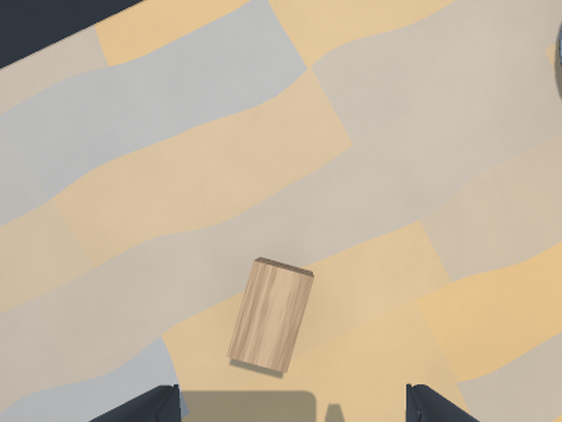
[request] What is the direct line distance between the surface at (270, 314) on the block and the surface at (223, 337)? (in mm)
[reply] roughly 48 mm
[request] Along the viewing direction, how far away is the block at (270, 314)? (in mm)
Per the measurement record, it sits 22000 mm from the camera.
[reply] That 22000 mm doesn't fit this picture. I'd estimate 218 mm.
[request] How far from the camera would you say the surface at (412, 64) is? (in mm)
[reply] roughly 255 mm
